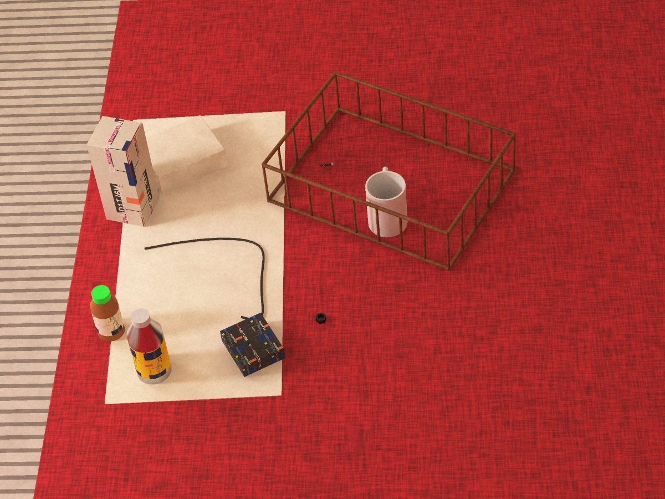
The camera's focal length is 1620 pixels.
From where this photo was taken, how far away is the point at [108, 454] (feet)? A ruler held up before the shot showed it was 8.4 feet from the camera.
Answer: 8.4 feet
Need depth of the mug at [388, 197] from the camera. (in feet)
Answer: 9.3 feet
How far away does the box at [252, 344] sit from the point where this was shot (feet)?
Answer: 8.7 feet
